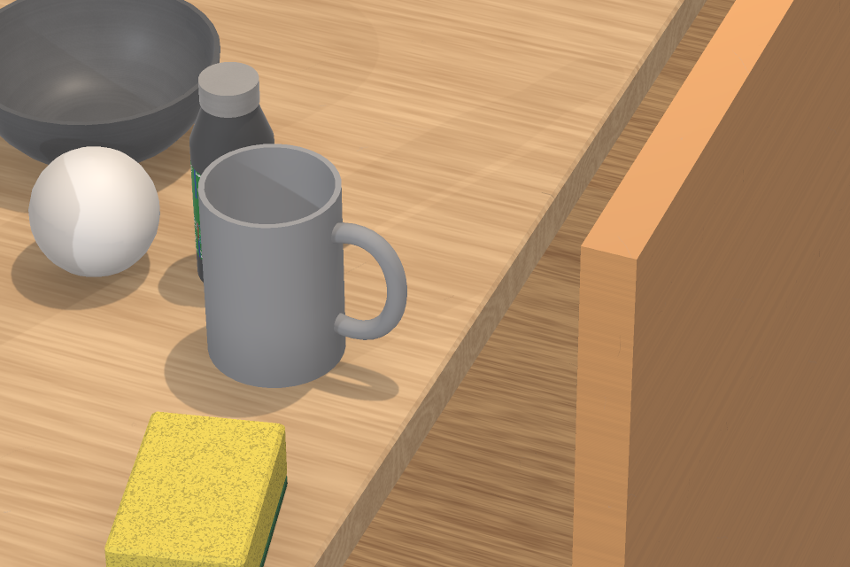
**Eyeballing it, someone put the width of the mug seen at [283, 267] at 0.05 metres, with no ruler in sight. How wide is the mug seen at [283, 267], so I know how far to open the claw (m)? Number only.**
0.1

